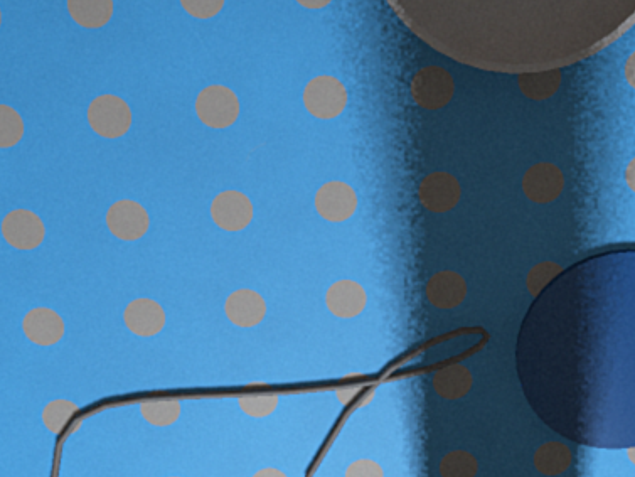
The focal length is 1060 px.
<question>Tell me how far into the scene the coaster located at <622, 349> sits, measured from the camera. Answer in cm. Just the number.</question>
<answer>42</answer>
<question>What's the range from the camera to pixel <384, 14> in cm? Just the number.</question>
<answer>39</answer>
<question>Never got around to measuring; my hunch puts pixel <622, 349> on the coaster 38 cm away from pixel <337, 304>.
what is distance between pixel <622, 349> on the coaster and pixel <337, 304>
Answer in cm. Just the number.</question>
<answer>12</answer>
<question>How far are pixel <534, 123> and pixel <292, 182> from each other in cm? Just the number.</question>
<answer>9</answer>
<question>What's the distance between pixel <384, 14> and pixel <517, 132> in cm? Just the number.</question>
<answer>7</answer>
